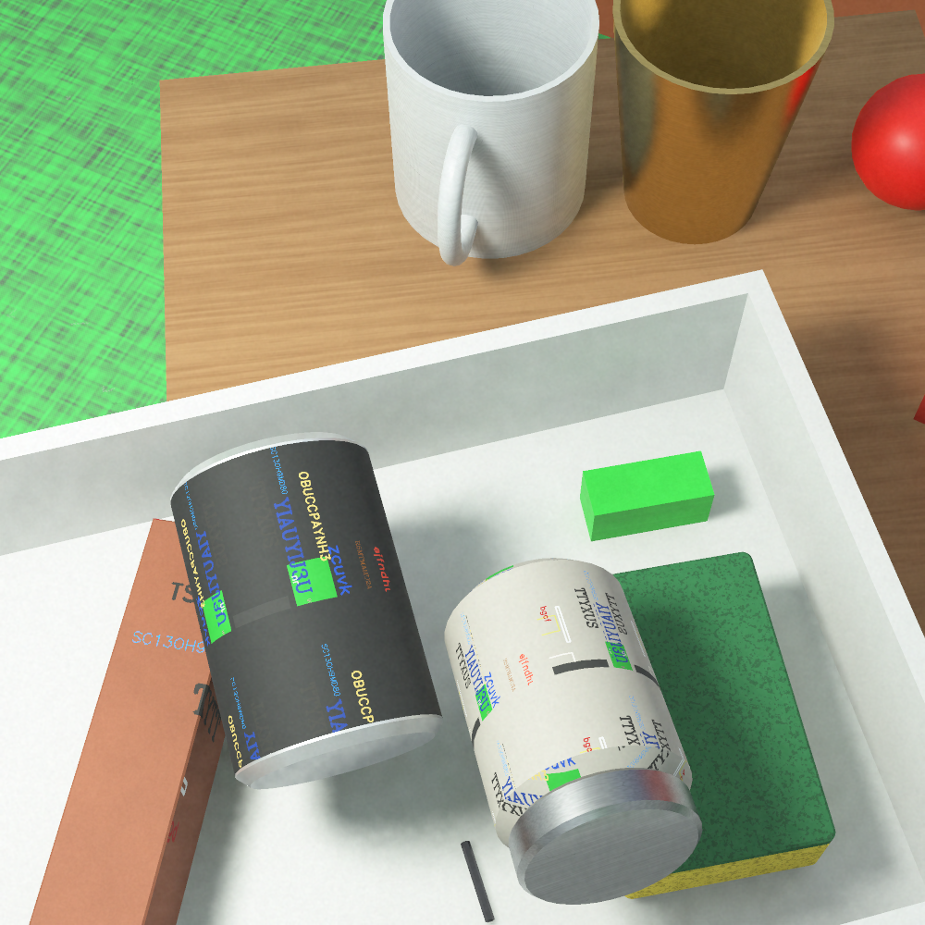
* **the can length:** 122 millimetres
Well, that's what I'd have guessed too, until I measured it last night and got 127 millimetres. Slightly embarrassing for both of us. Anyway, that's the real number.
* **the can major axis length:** 127 millimetres
